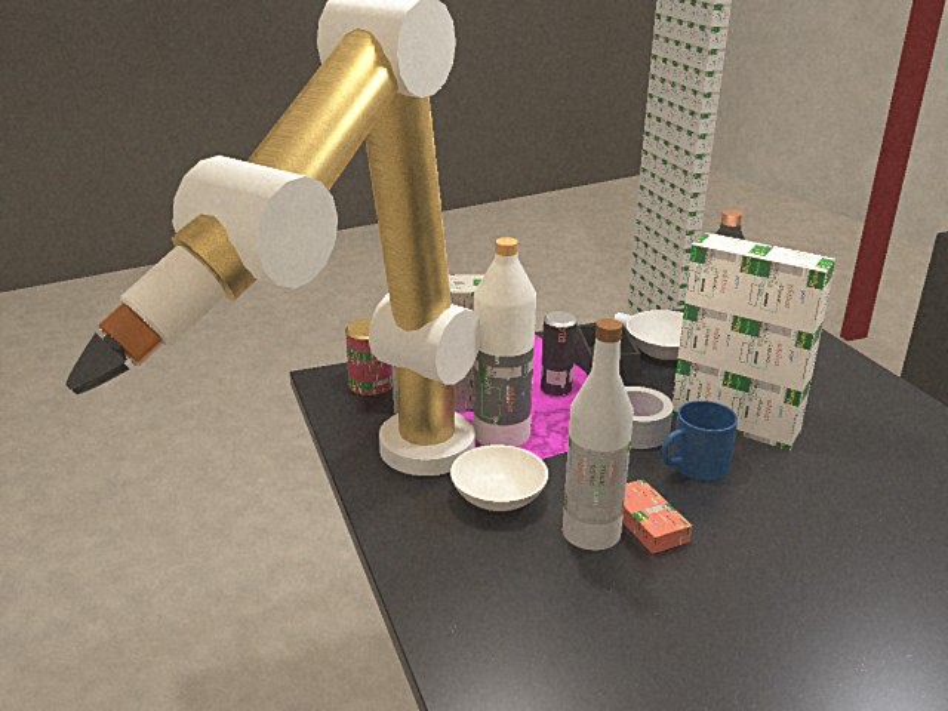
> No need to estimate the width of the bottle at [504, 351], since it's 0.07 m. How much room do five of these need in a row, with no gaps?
0.35 m.
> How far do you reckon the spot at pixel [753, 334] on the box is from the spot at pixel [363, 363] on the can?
0.55 m.
